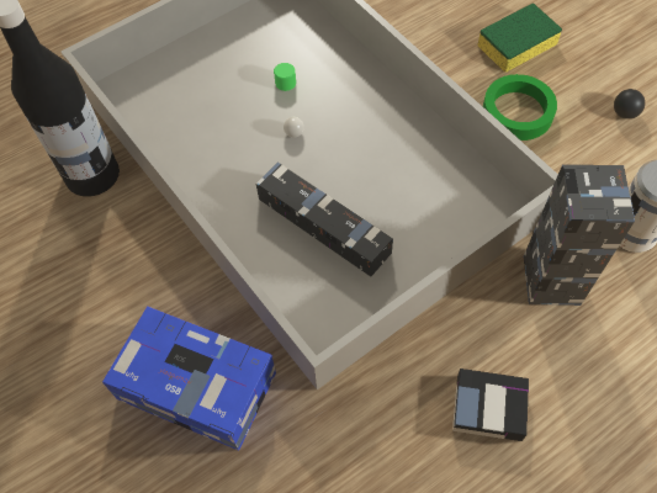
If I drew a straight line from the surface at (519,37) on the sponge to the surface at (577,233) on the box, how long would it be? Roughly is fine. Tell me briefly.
Around 45 cm.

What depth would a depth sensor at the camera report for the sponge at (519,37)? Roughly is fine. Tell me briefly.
It's roughly 112 cm from the lens.

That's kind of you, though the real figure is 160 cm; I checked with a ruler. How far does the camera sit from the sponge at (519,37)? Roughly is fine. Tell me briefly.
The stated value is 160 cm.

